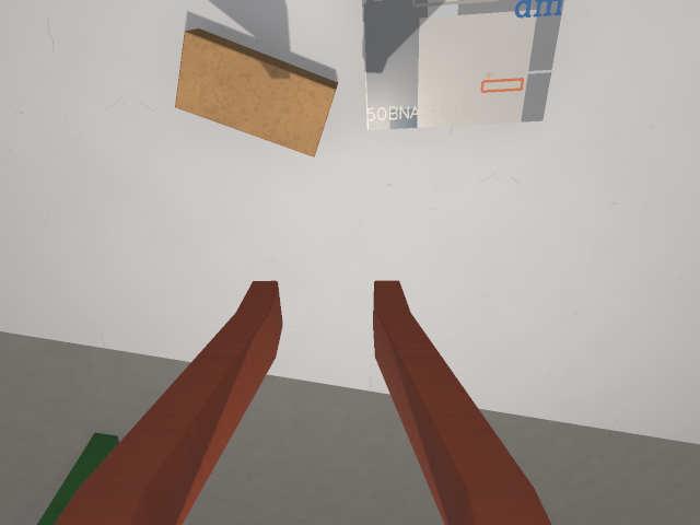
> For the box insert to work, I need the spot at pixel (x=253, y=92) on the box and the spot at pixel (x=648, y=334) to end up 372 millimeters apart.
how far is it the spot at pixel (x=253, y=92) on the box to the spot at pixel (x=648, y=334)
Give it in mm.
~444 millimeters
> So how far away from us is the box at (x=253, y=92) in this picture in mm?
~294 millimeters
